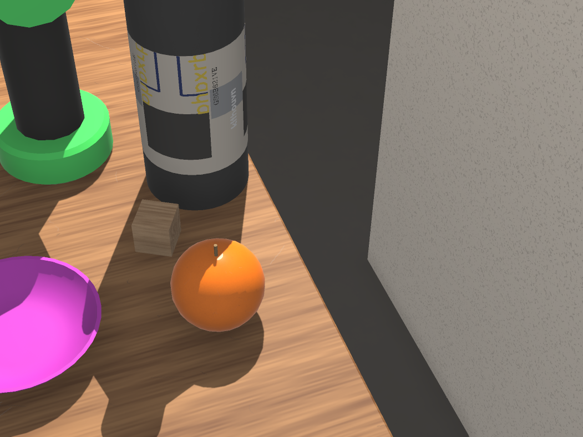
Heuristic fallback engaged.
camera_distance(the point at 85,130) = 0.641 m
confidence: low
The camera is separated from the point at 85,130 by 0.805 m.
